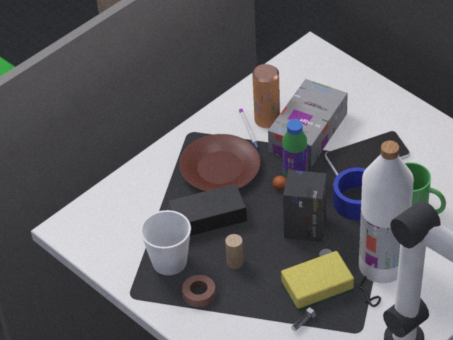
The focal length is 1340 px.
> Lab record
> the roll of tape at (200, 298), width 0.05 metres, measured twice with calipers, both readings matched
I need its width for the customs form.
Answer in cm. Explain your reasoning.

Actual size ≈ 5.0 cm (given)
So the width is 5.0 cm.
